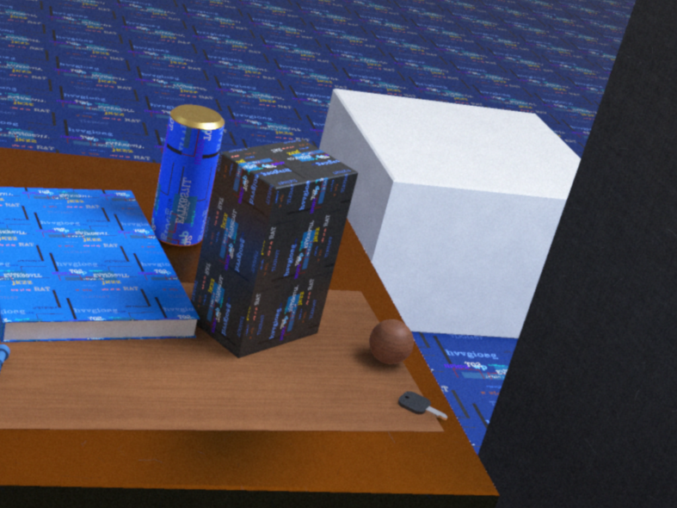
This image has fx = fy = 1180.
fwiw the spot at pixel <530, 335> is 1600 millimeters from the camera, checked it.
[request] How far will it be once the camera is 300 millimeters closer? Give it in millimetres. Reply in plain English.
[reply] Going by the figure you gave, it's 1300 millimeters.
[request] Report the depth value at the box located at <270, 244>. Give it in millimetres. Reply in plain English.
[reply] The box located at <270, 244> is at a depth of 982 millimeters.
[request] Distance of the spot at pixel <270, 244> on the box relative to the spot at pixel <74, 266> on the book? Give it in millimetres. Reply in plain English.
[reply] A string stretched from the spot at pixel <74, 266> on the book to the spot at pixel <270, 244> on the box would measure 201 millimeters.
